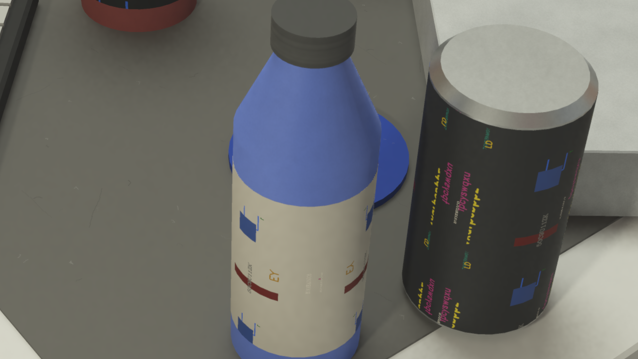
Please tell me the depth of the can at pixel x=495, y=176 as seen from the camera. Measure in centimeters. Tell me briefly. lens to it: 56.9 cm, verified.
56.9 cm, as you mentioned.

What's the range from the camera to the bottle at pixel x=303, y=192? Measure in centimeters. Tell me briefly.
53.6 cm.

